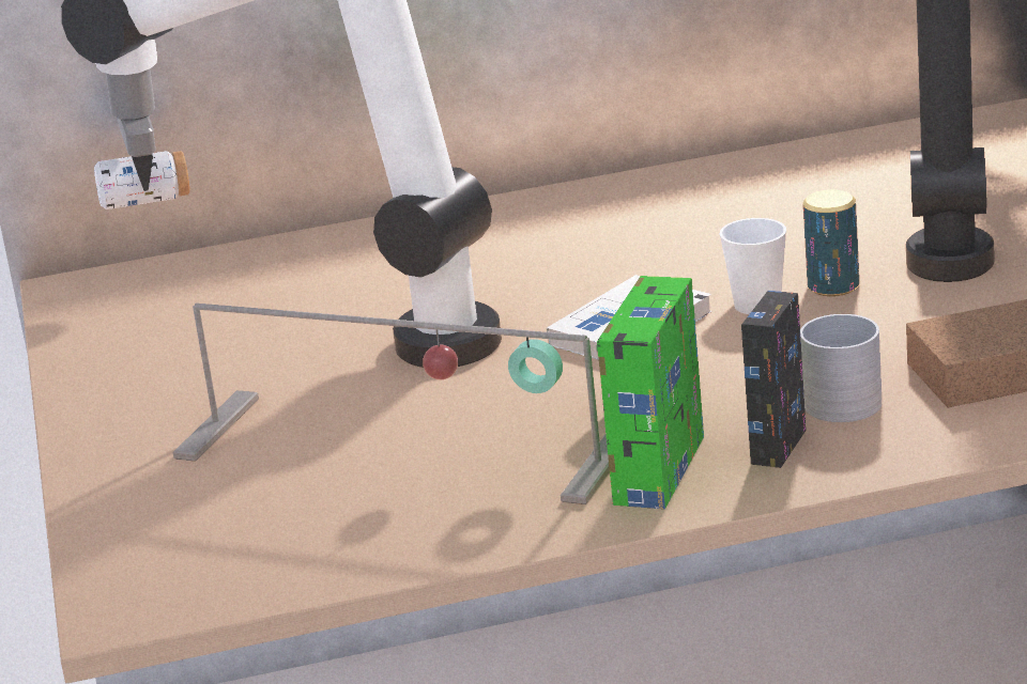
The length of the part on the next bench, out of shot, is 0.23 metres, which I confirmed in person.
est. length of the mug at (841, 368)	0.13 metres.
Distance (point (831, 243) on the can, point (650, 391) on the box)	0.56 metres.
